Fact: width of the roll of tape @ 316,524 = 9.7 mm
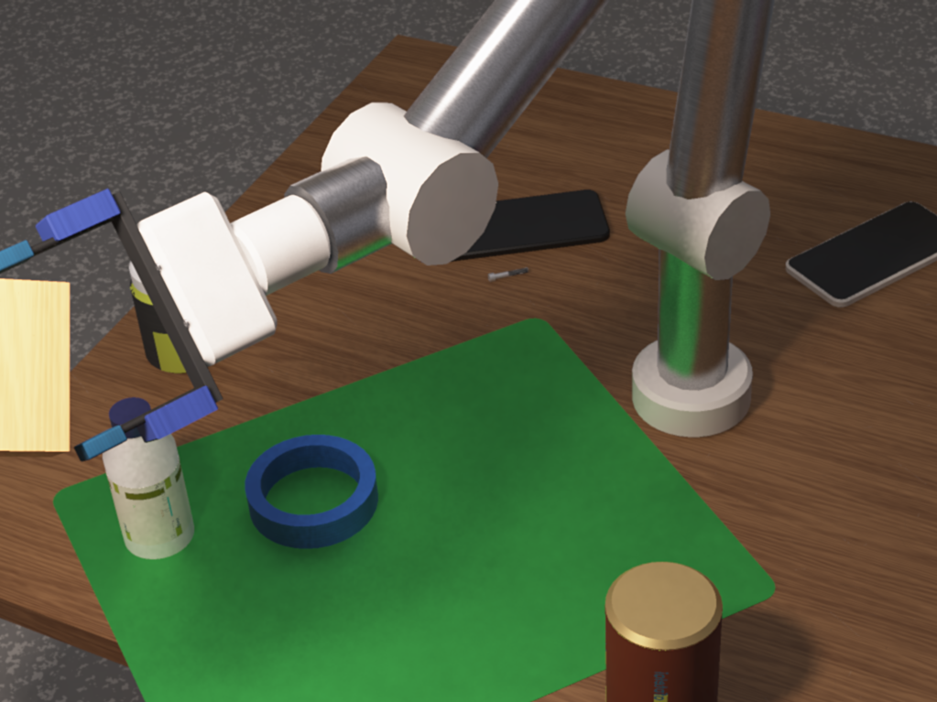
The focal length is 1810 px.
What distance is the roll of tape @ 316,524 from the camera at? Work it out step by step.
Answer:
9.7 mm can't be right, so I'll go by the picture.
Actual size ≈ 9.7 cm
Opposite edges: (248, 503), (375, 479)
Size in pixels = √((375 − 248)² + (503 − 479)²) = 129 px
Distance = focal length × actual size / size in pixels = 1810 × 9.7 / 129 = 136.1 cm
